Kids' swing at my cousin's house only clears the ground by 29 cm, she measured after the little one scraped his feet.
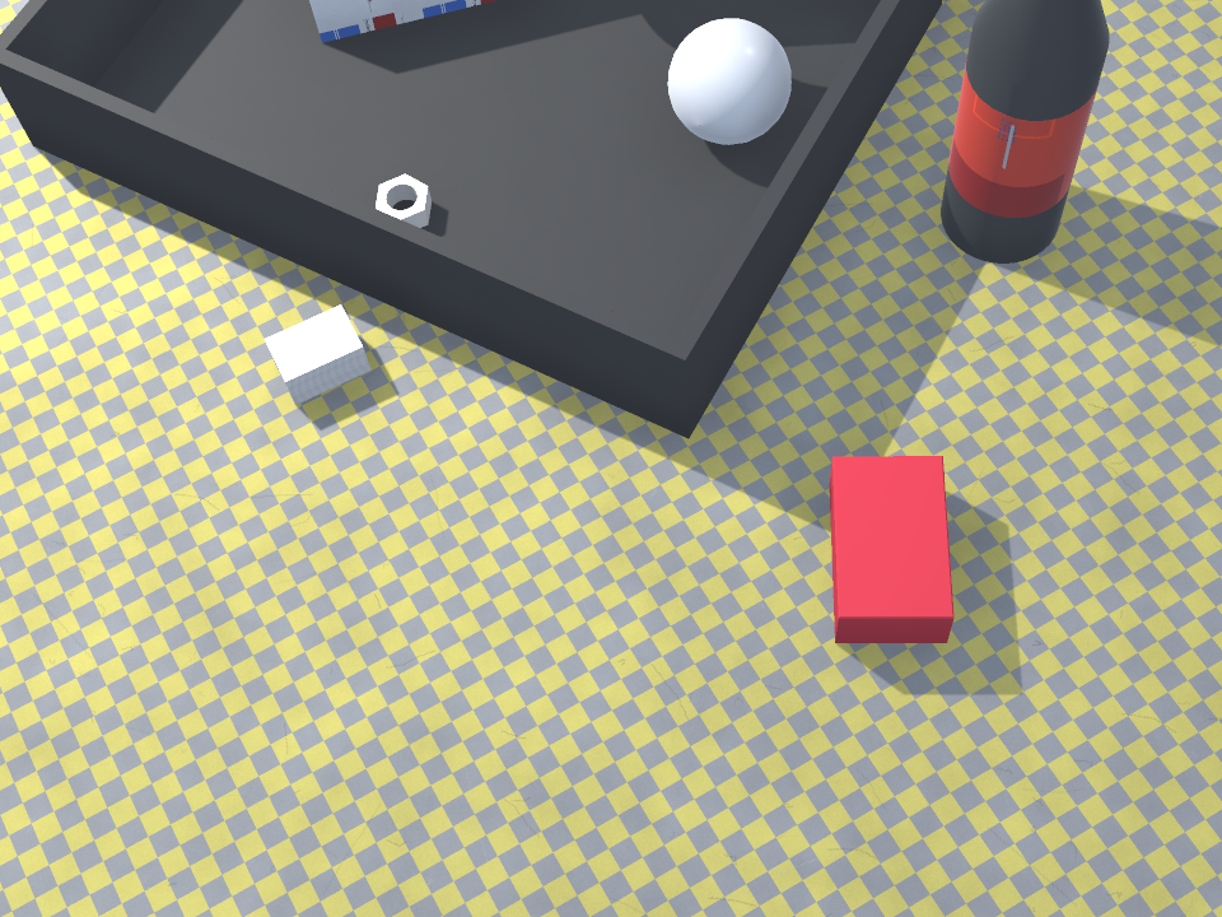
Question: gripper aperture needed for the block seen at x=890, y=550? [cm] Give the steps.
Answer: Depth ≈ 81.2 cm
Opposite edges: (831, 551), (948, 547)
Apparent size = √((948 − 831)² + (551 − 547)²) = 117 px
Focal length ≈ 1820 px
True size = depth × apparent size ÷ focal length = 81.2 × 117 ÷ 1820 = 5.2 cm
